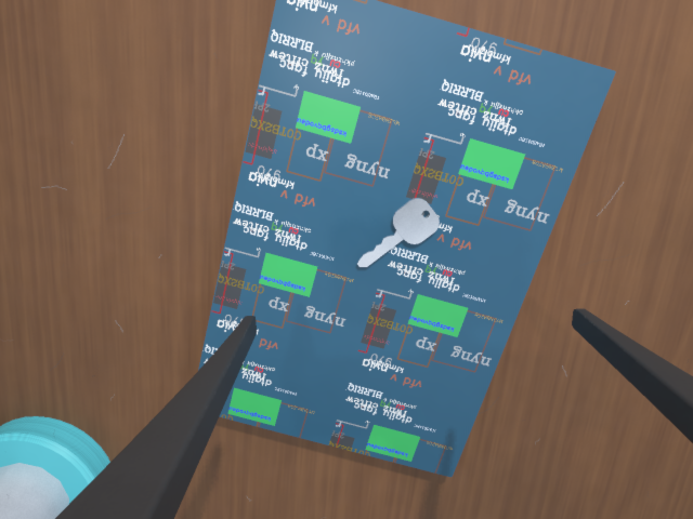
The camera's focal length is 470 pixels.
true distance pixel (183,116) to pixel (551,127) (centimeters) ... 18.6
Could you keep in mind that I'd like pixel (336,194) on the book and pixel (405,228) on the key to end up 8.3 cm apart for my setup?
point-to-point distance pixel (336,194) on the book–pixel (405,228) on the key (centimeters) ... 4
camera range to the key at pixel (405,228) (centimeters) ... 24.1
